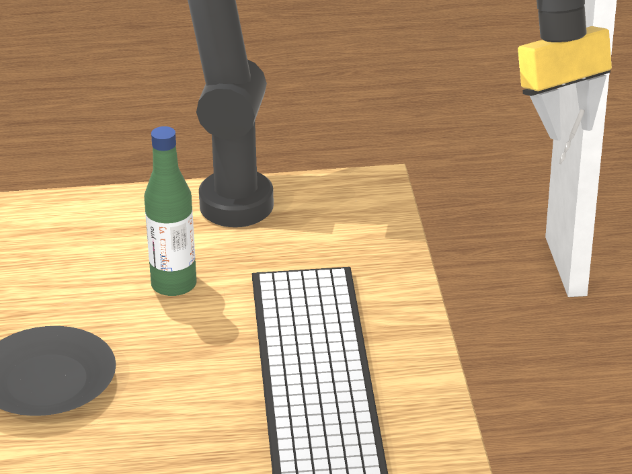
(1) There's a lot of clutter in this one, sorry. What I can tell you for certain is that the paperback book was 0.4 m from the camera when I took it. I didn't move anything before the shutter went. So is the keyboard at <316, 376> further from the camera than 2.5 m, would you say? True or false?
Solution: False
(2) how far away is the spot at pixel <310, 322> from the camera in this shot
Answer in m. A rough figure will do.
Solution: 2.2
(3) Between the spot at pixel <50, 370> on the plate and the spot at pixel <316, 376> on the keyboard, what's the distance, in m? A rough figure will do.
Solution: 0.3
